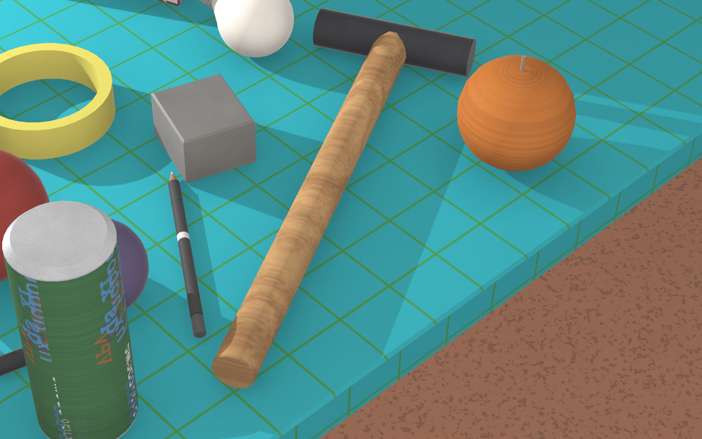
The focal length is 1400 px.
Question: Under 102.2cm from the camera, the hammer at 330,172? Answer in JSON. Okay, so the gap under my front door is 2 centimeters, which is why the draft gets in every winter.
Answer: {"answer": true}

